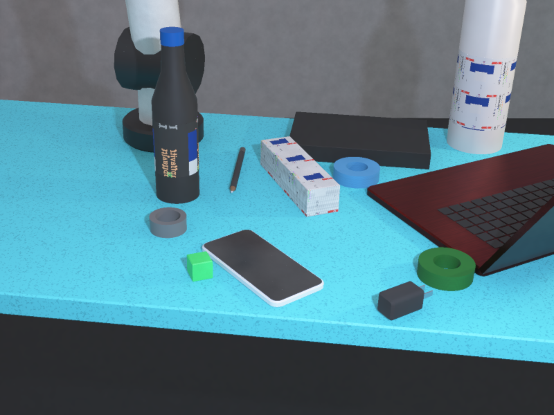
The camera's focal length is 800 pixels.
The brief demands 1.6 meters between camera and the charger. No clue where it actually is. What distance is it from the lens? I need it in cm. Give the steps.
True span ≈ 5.4 cm
Edges: (377, 309), (424, 291)
Span in the image = √((424 - 377)² + (309 - 291)²) = 50 px
Distance from the camera = focal length · true span / span in the image = 800 · 5.4 / 50 = 86.4 cm
